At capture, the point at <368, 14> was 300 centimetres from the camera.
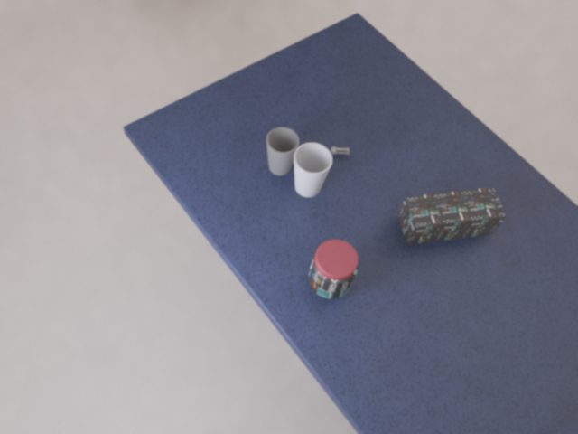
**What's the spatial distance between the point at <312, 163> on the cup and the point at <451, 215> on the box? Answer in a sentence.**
It comes to 34.6 centimetres.

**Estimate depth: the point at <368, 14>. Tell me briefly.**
Based on your figure, 300 centimetres.

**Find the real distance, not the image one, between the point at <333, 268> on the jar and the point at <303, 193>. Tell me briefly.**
26.7 centimetres

